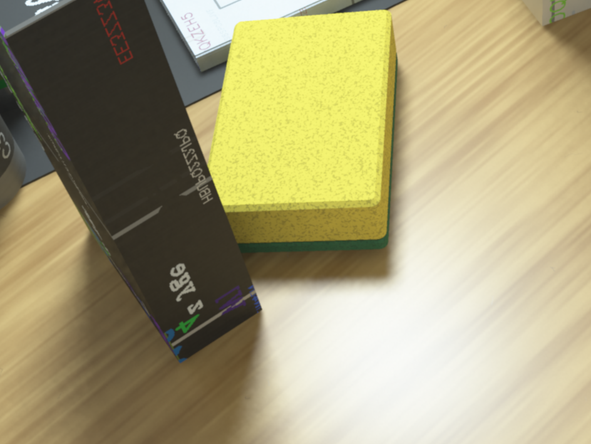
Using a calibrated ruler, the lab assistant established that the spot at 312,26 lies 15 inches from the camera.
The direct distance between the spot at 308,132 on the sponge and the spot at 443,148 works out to 2 inches.
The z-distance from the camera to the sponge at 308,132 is 14 inches.
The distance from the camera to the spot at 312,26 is 15 inches.
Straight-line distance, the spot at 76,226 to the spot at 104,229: 4 inches.
